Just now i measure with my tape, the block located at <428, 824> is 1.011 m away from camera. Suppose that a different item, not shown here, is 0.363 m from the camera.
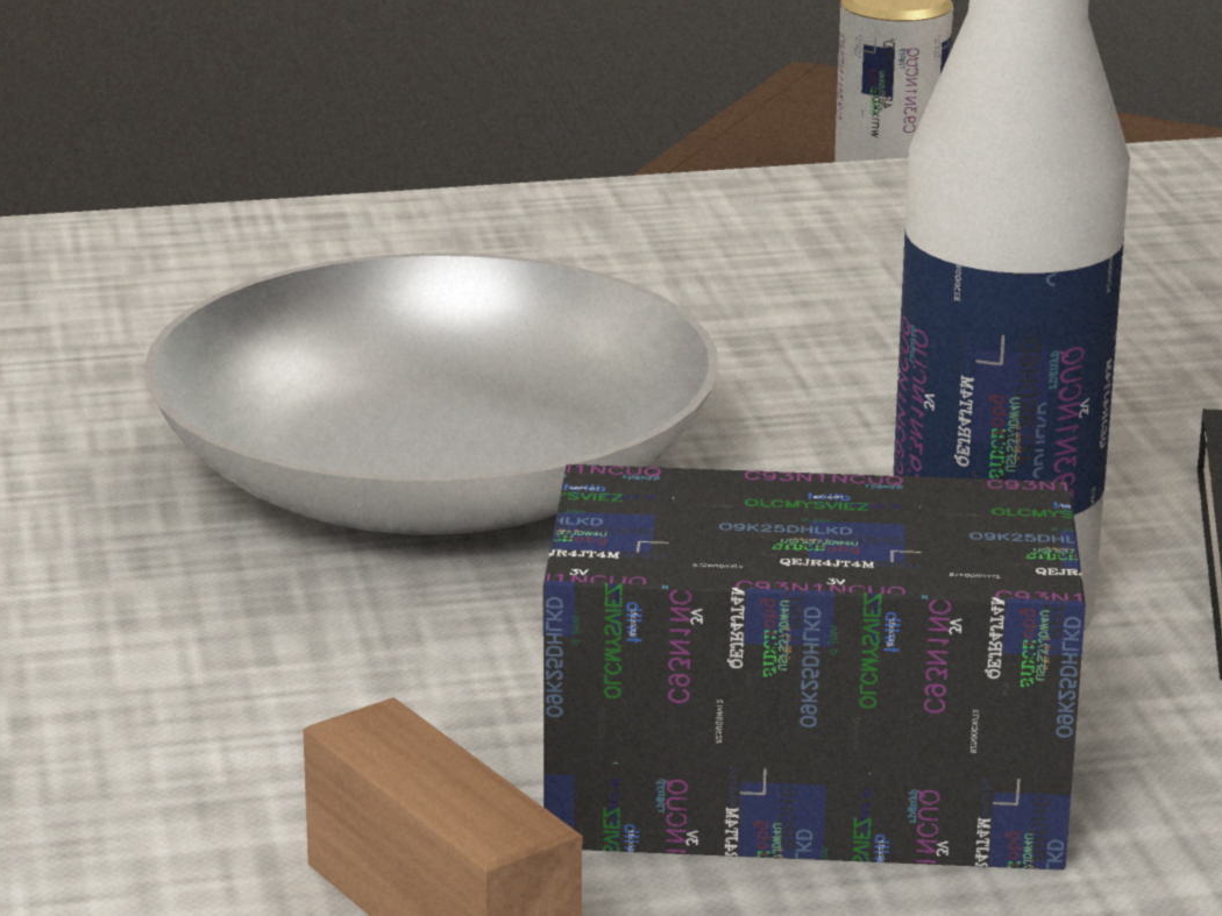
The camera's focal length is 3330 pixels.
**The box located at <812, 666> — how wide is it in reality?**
0.171 m

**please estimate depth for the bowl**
1.416 m

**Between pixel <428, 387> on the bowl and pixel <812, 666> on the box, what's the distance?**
0.394 m

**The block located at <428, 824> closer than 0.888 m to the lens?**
no

